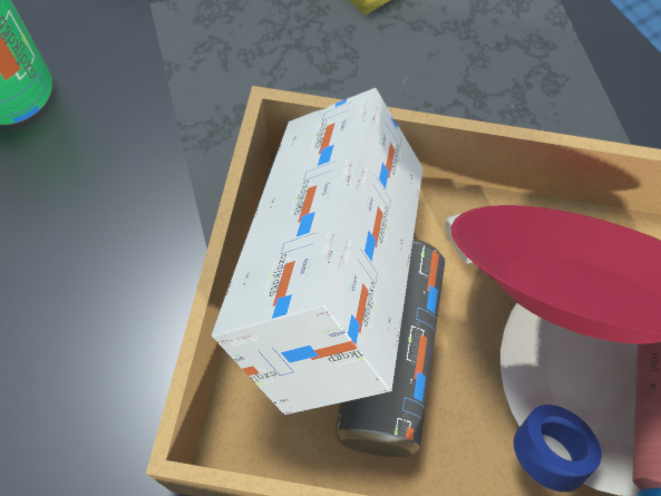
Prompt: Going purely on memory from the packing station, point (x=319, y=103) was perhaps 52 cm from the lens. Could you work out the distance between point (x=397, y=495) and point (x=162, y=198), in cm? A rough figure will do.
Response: 27 cm

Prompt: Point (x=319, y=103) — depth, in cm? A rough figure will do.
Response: 55 cm

